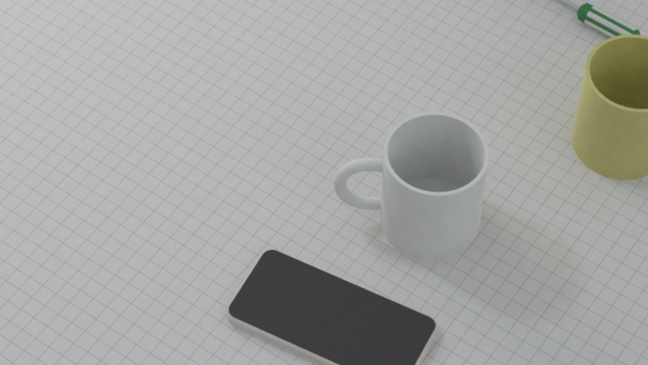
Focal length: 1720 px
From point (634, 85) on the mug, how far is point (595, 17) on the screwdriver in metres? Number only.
0.09

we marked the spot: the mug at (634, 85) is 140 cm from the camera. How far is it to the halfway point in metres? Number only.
0.7

